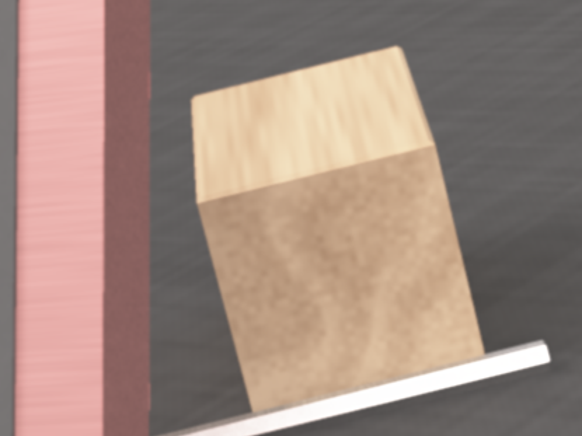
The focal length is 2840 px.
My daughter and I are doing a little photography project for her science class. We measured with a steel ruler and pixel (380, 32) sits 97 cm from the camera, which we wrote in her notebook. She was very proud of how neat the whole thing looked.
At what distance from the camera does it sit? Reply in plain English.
The distance between the lens and pixel (380, 32) is 97 cm.
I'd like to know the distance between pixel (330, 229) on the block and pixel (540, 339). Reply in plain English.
A string stretched from pixel (330, 229) on the block to pixel (540, 339) would measure 6 cm.
